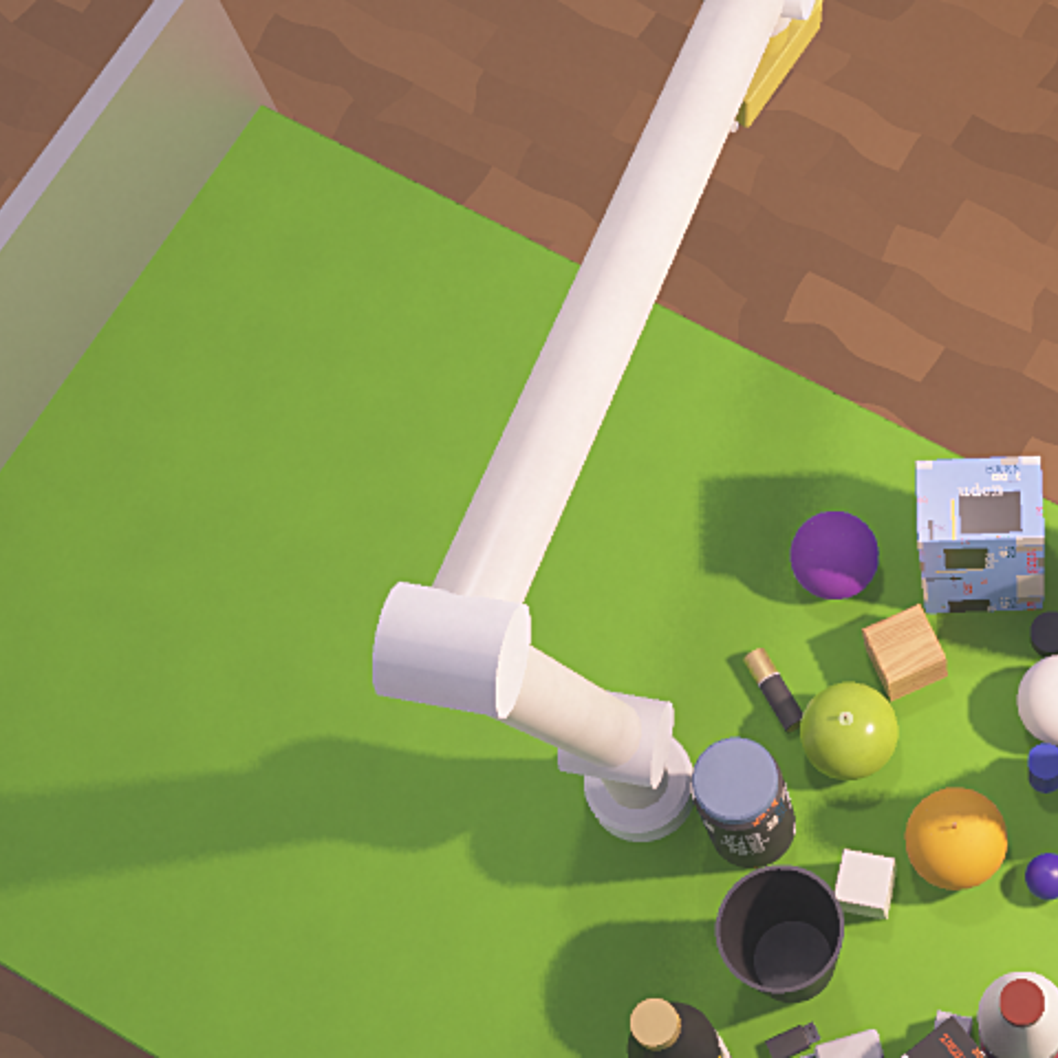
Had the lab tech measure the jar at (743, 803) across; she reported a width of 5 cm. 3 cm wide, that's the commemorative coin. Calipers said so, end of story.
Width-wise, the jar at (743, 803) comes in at 5 cm.
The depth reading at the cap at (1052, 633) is 167 cm.
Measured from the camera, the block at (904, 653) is 164 cm away.
